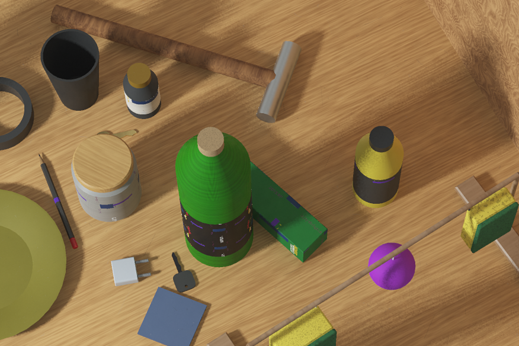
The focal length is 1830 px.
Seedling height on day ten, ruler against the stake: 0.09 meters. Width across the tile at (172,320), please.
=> 0.07 meters
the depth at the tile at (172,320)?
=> 2.31 meters
